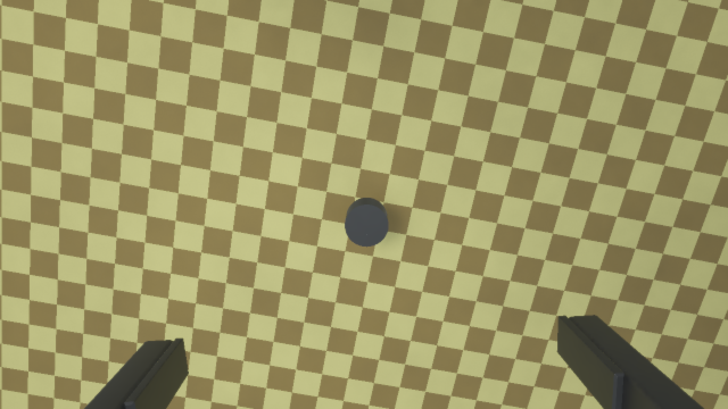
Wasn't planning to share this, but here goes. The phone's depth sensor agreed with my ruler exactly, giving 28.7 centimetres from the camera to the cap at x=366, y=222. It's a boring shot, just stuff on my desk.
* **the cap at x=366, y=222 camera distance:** 28.7 centimetres
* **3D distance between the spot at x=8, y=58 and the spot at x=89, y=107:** 5.5 centimetres
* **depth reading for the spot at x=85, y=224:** 31 centimetres
